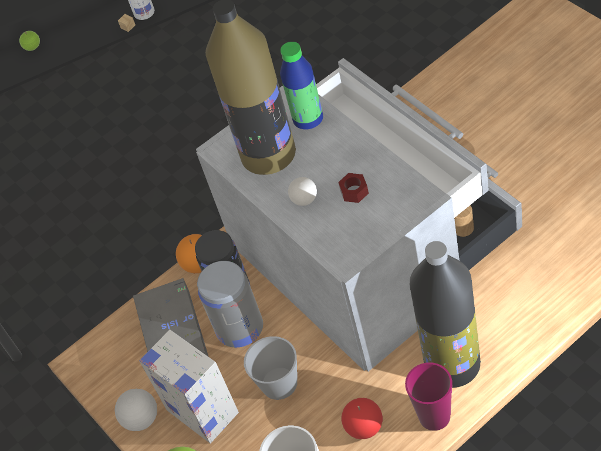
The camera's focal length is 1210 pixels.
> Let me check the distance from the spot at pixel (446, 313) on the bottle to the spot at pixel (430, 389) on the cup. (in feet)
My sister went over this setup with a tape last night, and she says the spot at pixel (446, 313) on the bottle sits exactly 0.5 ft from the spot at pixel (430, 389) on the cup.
0.5
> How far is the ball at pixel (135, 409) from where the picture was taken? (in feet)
5.2
